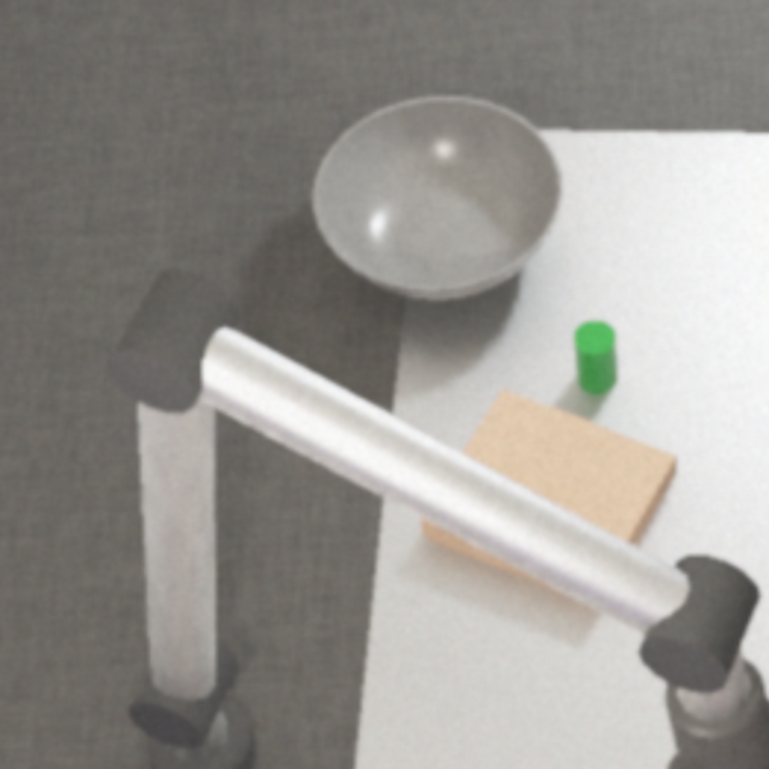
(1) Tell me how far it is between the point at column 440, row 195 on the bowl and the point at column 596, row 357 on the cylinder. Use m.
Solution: 0.23 m
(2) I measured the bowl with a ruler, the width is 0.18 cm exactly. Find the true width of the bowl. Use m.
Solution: Roughly 0.18 m. The 0.18 cm figure must have the wrong number or unit.
